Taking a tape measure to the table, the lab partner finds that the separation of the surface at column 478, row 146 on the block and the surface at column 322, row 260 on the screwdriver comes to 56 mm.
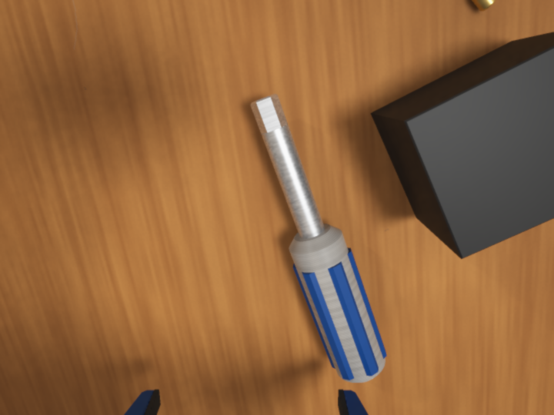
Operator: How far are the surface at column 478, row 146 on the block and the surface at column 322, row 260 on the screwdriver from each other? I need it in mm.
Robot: 56 mm.
